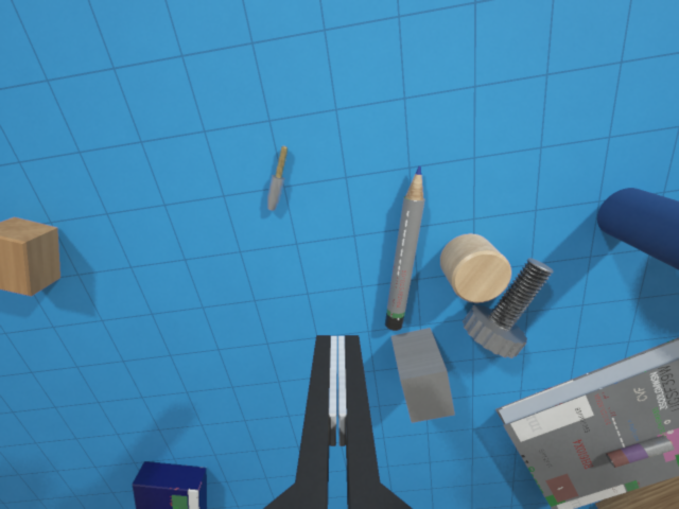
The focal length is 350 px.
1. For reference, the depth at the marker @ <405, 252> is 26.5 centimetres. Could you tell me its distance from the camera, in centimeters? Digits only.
26.5
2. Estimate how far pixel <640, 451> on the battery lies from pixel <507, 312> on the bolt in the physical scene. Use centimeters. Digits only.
22.6
